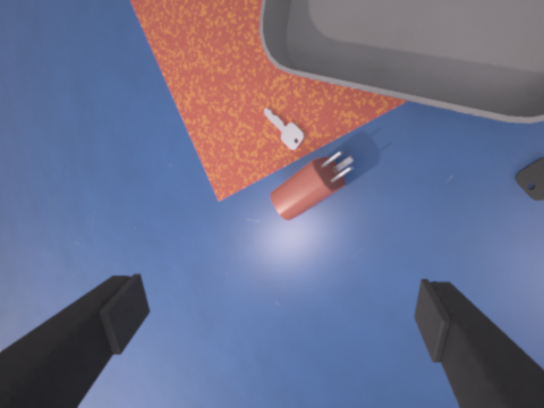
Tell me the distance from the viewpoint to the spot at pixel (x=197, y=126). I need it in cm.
About 31.2 centimeters

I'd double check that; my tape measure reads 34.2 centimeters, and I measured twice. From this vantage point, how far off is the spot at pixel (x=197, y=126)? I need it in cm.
34.2 centimeters

